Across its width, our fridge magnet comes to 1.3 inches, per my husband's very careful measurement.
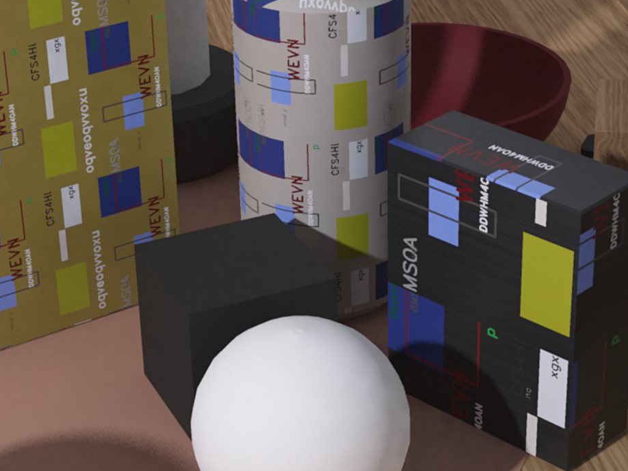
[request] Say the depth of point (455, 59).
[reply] The camera is 31.9 inches from point (455, 59).
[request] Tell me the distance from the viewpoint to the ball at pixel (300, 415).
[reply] Roughly 20.1 inches from the viewpoint.
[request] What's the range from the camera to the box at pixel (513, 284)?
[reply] Depth: 22 inches.
